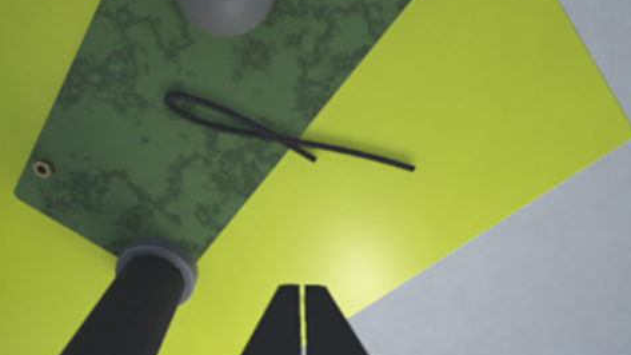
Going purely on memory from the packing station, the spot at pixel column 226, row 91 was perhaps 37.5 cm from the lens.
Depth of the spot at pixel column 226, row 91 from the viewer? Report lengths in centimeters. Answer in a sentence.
The depth at the spot at pixel column 226, row 91 is 31.9 cm.

